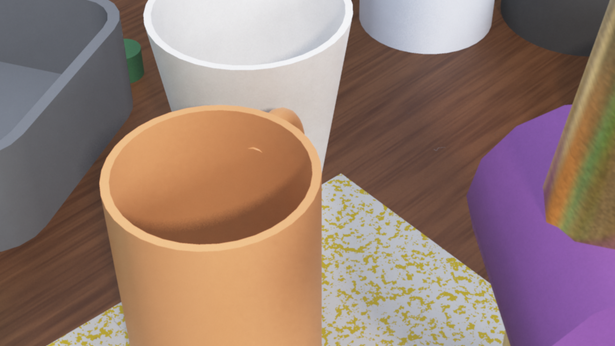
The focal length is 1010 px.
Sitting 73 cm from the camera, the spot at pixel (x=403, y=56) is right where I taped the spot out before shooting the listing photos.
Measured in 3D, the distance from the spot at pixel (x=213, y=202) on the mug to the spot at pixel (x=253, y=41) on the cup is 15.4 cm.
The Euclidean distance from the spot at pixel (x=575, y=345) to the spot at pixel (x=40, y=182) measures 36.9 cm.
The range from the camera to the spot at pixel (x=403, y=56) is 73 cm.
